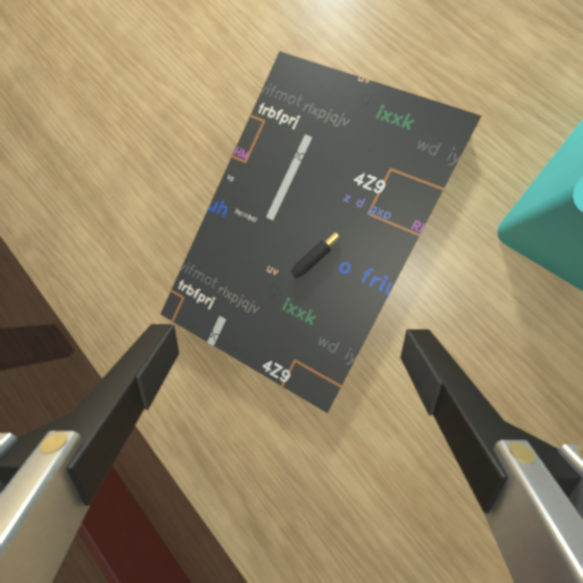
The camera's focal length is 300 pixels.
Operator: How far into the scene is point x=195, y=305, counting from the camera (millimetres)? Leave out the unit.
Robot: 253
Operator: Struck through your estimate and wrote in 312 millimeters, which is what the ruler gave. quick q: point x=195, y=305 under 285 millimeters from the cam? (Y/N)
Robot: N
